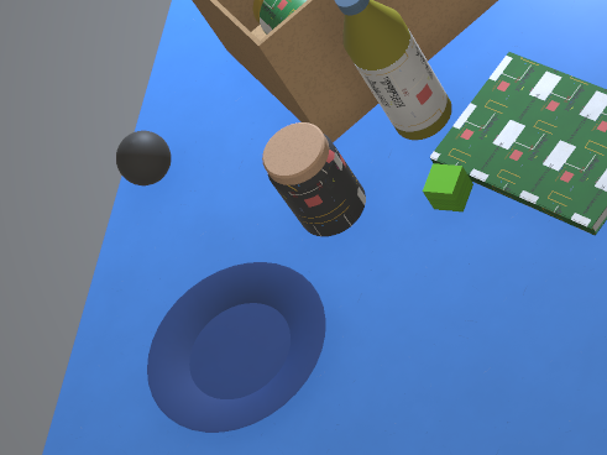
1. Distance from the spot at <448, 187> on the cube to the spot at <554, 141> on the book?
0.11 m
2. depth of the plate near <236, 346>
2.13 m
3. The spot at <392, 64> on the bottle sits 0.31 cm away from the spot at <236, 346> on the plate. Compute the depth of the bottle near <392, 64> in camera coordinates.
2.09 m
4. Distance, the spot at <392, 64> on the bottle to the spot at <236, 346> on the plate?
It looks closer to 0.31 m, so I'd double-check that 0.31 cm.
